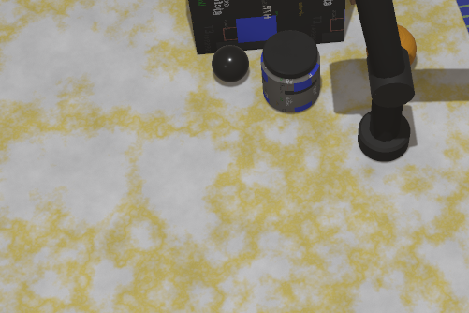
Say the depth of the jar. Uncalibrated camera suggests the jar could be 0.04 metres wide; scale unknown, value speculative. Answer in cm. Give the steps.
Physical size ≈ 8.4 cm
Endpoints: (261, 71), (319, 71)
Apparent size = 319 - 261 = 58 px
Focal length ≈ 980 px
Distance from the camera = focal length · physical size / apparent size = 980 · 8.4 / 58 = 141.9 cm
